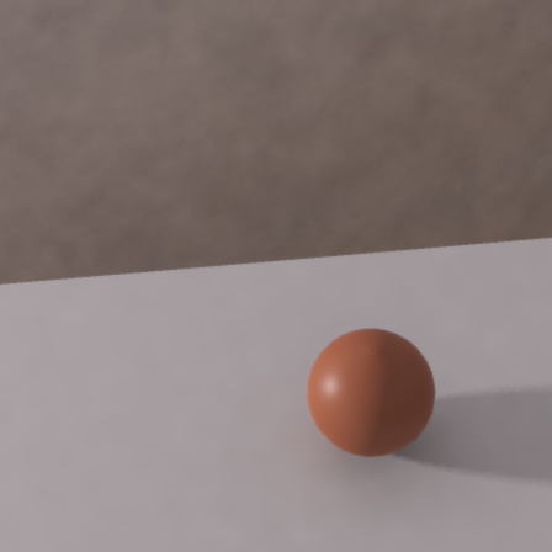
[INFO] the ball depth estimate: 13.8 inches.
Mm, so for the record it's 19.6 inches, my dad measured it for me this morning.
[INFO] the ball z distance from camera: 19.6 inches.
